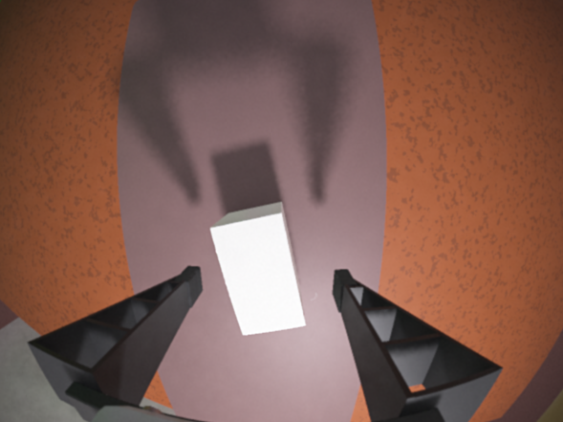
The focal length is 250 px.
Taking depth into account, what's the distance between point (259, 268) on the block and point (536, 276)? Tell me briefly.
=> Straight-line distance, point (259, 268) on the block to point (536, 276): 33.9 centimetres.
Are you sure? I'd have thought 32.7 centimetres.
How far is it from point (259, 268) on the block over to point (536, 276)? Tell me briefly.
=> Straight-line distance, point (259, 268) on the block to point (536, 276): 33.9 centimetres.
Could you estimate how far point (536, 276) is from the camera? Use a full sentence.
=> Seen from the camera, point (536, 276) lies at a depth of 19.2 centimetres.
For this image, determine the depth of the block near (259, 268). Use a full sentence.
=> The block near (259, 268) is at a depth of 13.6 centimetres.
